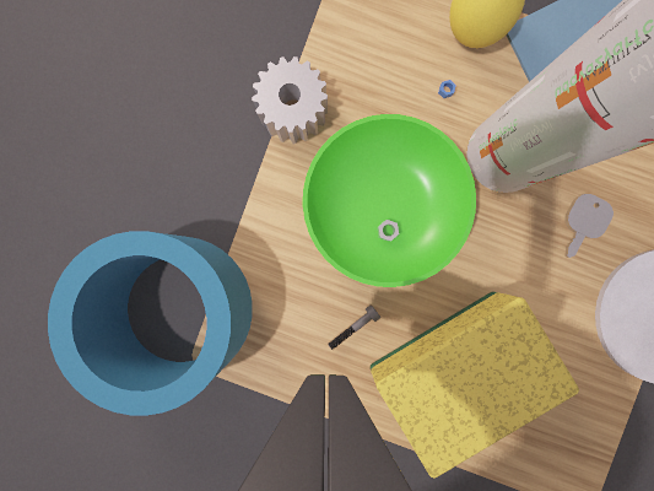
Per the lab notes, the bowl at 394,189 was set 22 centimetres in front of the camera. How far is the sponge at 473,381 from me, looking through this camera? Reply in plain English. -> The sponge at 473,381 has a depth from the camera of 18.4 centimetres.
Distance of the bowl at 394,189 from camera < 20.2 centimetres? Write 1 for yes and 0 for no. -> 0
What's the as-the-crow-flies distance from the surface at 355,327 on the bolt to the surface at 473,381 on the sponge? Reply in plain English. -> Taking depth into account, the surface at 355,327 on the bolt and the surface at 473,381 on the sponge are 7.8 centimetres apart.
